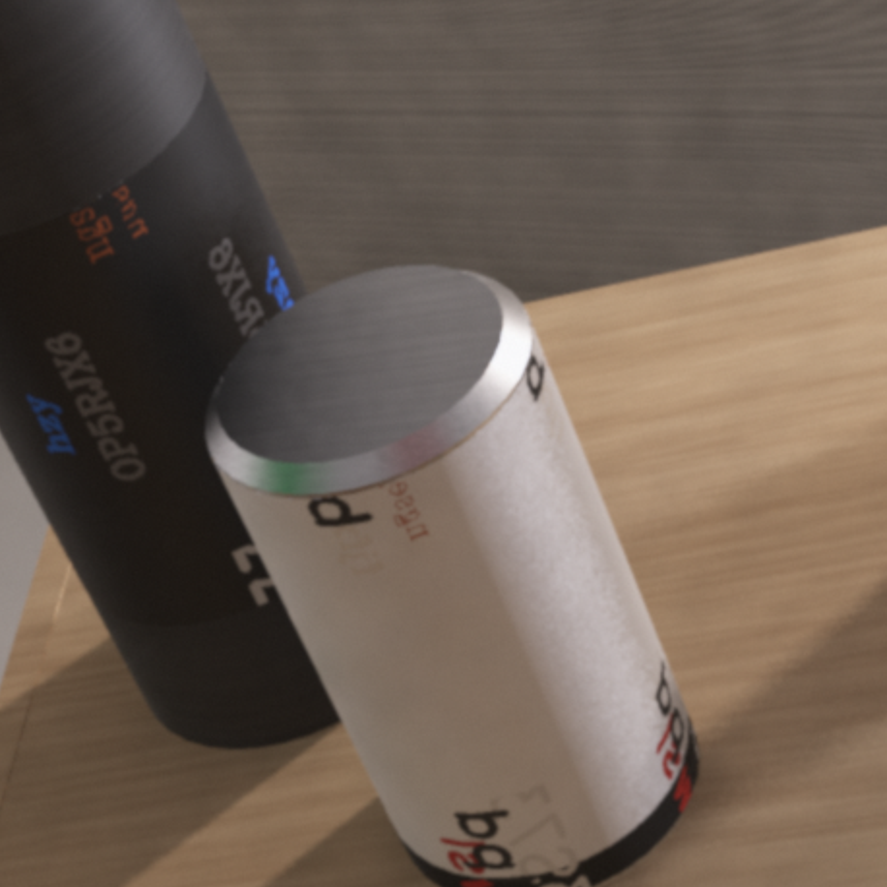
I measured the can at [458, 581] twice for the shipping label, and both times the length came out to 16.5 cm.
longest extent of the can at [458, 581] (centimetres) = 16.5
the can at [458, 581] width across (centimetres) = 7.9
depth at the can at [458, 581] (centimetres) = 63.7
